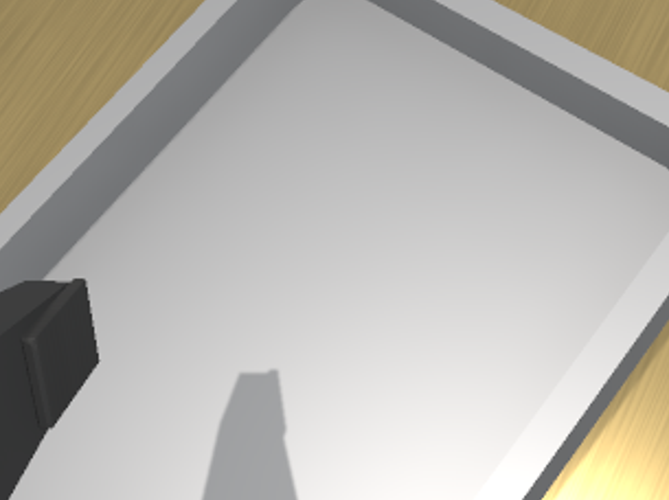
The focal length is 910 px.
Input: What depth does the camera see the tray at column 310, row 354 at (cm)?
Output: roughly 19 cm
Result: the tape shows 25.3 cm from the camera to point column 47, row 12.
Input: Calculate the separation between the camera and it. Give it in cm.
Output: 25.3 cm
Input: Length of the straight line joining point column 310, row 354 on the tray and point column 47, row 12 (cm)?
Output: roughly 12.8 cm
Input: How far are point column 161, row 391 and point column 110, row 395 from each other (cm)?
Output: roughly 1.1 cm
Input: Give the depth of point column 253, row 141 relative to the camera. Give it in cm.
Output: roughly 21.5 cm
